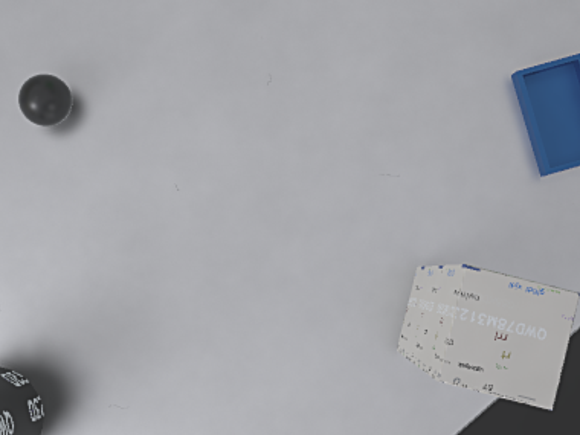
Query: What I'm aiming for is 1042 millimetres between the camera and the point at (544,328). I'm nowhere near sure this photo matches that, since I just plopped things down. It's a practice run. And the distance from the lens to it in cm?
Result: ~50.5 cm
